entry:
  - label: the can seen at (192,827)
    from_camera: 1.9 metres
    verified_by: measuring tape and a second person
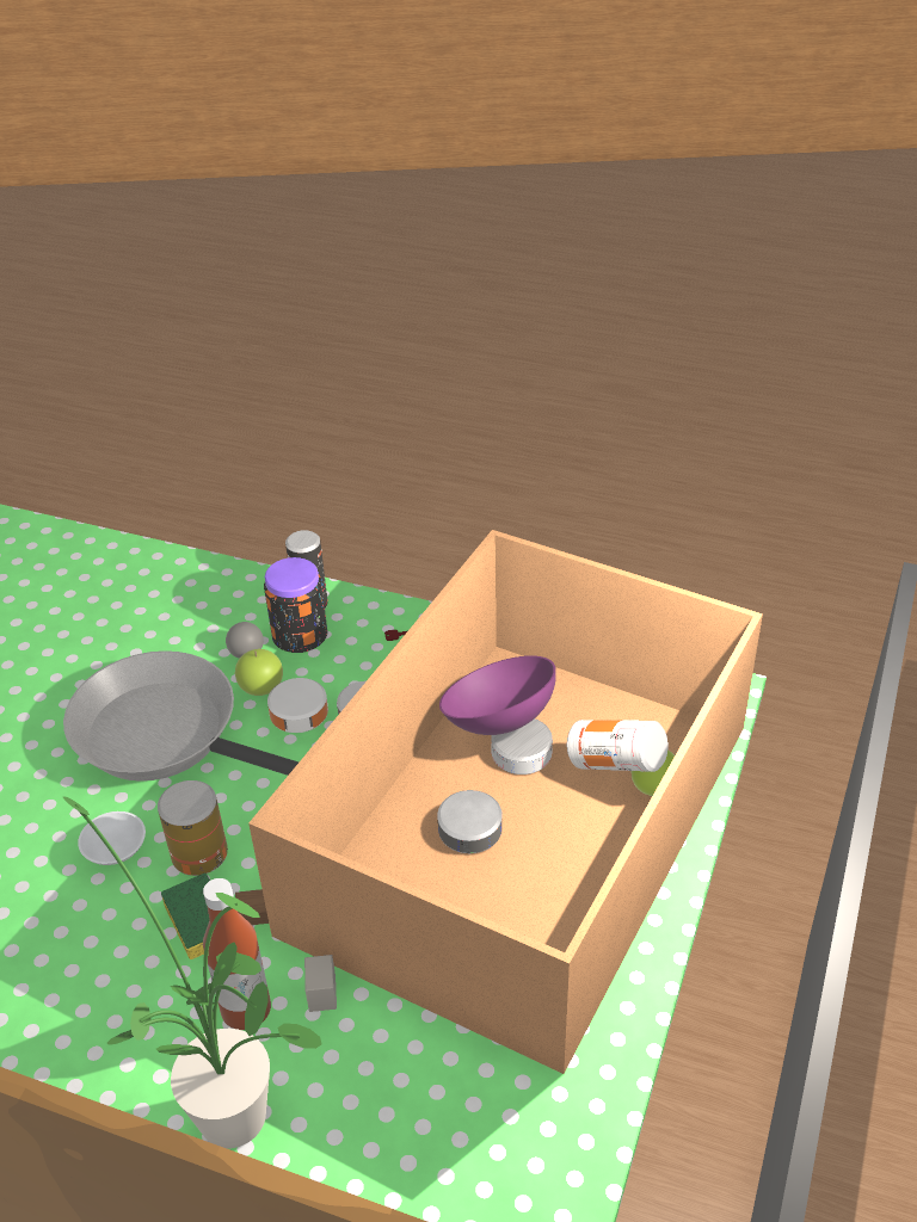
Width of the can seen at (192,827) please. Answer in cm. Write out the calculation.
Distance ≈ 190.0 cm (from the question)
Edges: (165, 834), (221, 820)
Size in pixels = √((221 - 165)² + (834 - 820)²) = 58 px
Focal length ≈ 1340 px
Physical size = distance × size in pixels / focal length = 190.0 × 58 / 1340 = 8.2 cm
